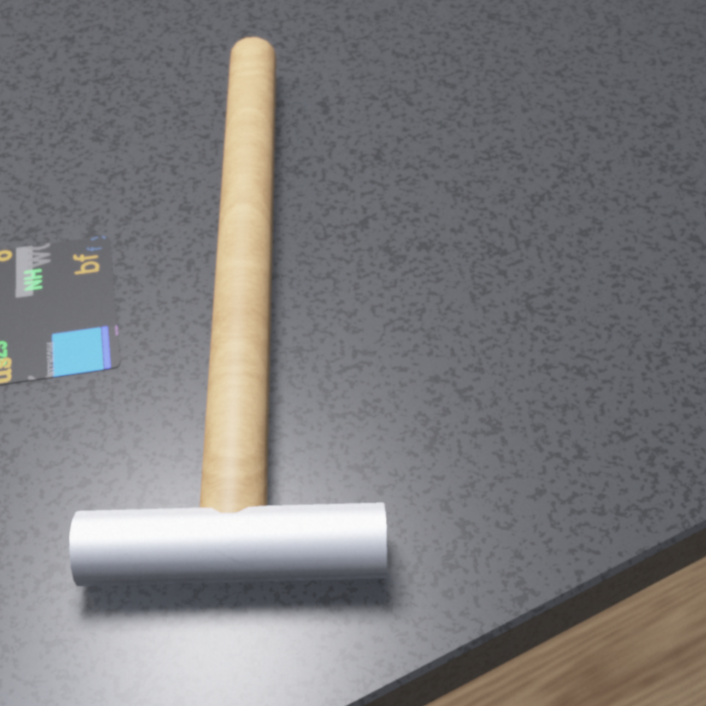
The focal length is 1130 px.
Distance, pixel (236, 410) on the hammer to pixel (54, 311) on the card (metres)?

0.121 metres.

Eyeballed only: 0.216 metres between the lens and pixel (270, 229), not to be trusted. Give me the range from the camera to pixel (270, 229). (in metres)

0.516 metres.

